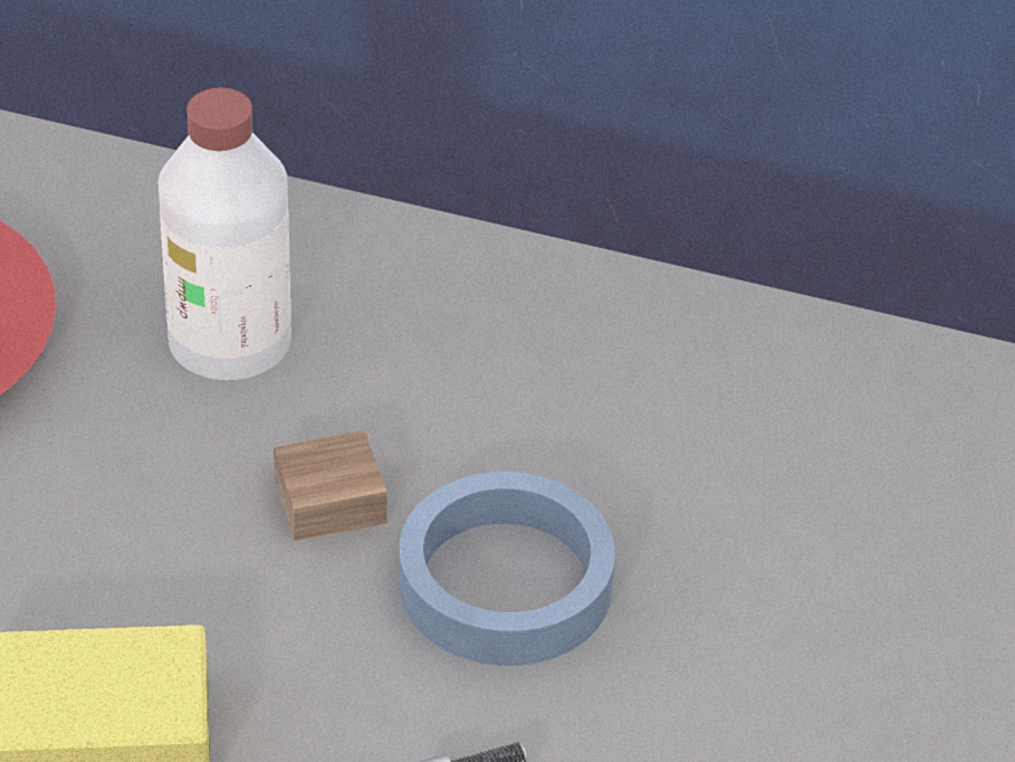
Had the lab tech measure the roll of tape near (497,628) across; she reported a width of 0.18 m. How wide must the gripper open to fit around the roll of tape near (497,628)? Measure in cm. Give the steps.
Real size ~ 18.0 cm (your figure)
So the width is 18.0 cm.
